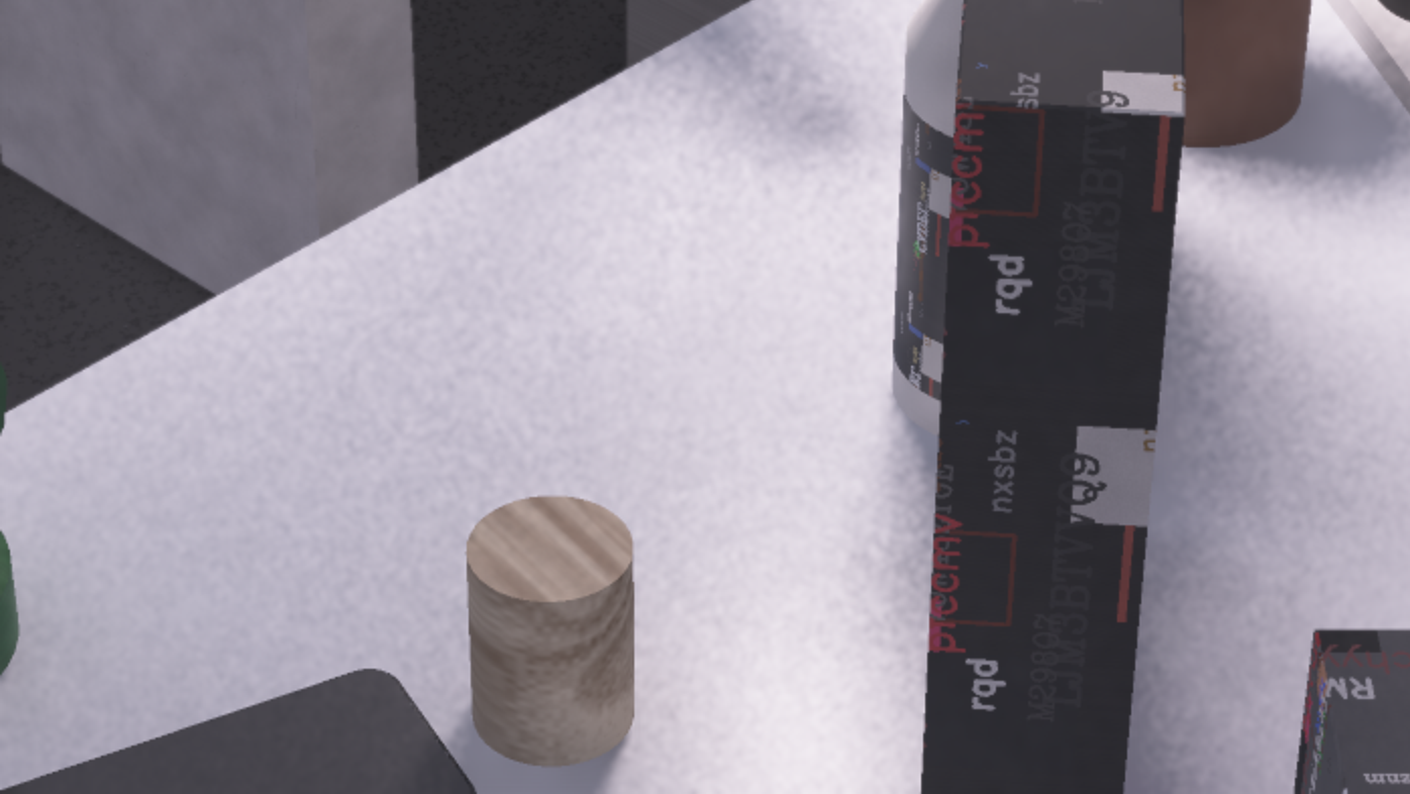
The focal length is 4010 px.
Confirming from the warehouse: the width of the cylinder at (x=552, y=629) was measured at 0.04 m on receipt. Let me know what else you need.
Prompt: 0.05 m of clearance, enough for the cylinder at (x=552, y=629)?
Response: Yes.

